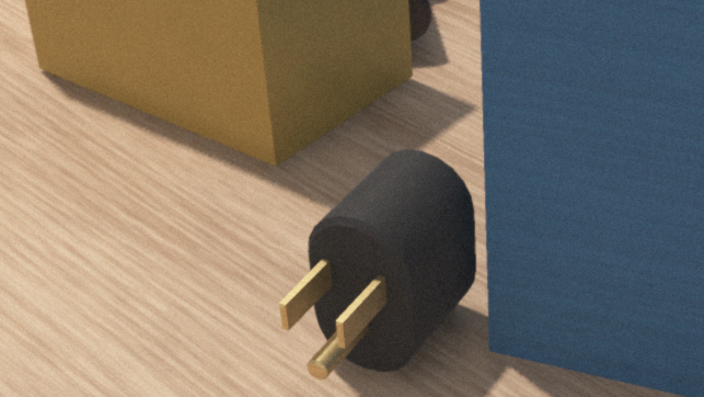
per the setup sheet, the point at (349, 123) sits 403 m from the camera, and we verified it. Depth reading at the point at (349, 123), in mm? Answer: 403 m can't be right. It looks like about 403 millimetres.
